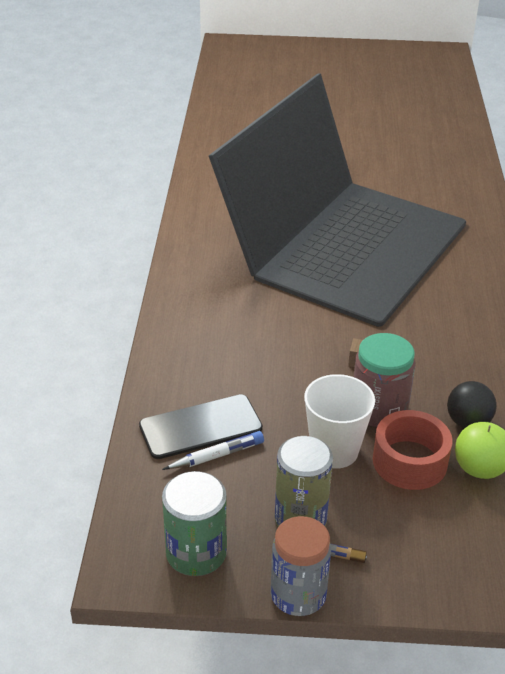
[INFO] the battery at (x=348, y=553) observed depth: 120 centimeters.
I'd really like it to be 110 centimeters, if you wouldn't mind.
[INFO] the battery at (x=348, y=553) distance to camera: 120 centimeters.
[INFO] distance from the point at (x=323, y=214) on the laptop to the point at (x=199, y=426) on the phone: 57 centimeters.
